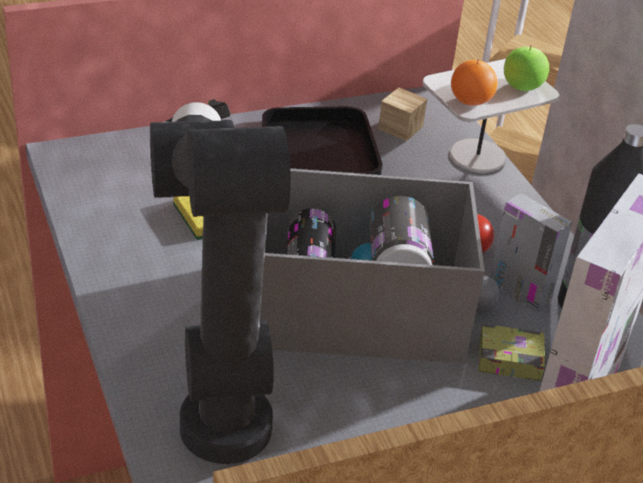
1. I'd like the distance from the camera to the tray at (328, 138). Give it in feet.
7
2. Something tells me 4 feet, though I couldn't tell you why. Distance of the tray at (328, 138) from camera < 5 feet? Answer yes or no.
no
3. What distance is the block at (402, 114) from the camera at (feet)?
7
